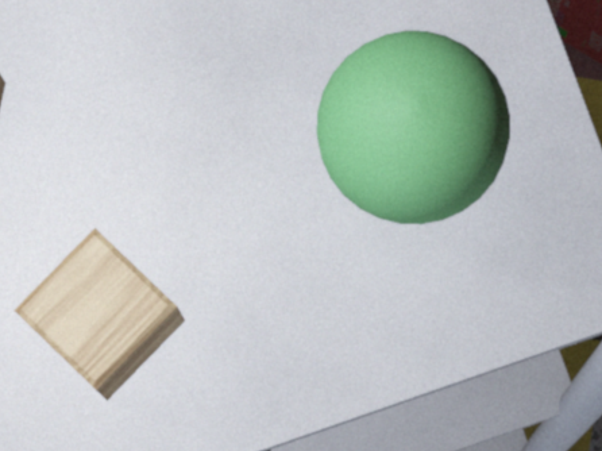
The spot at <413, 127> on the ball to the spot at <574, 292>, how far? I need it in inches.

Around 2.5 inches

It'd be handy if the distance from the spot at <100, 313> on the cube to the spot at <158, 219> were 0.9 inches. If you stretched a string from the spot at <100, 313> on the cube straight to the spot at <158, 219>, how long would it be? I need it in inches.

Around 1.5 inches

